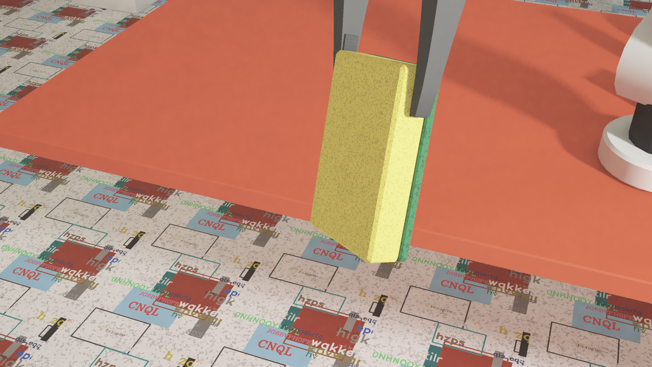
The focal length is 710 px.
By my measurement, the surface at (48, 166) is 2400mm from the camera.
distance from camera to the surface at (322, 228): 508mm
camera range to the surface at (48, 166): 2400mm
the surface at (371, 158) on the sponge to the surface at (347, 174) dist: 31mm
